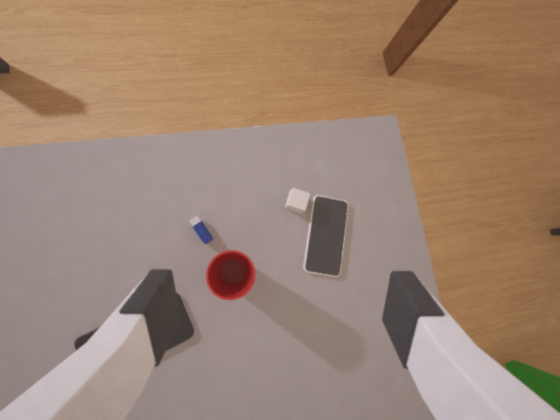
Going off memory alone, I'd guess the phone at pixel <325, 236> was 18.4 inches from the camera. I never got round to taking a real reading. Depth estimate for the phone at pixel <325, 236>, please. ~19.1 inches.
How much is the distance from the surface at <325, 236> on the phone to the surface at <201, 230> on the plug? ~8.5 inches.
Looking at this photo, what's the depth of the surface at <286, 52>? ~56.4 inches.
